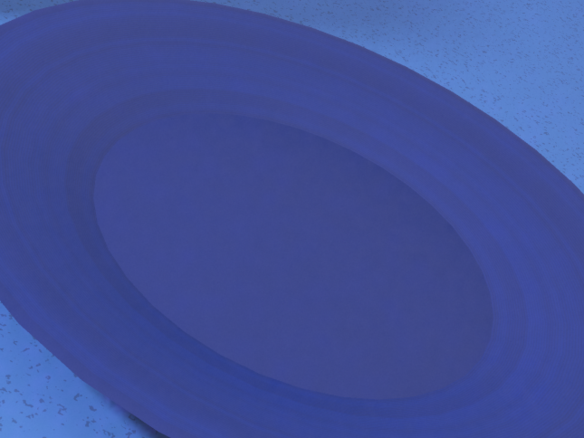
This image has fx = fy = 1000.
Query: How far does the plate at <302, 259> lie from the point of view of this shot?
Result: 26.1 cm
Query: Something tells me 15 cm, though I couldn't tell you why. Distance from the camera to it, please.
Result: 26.1 cm
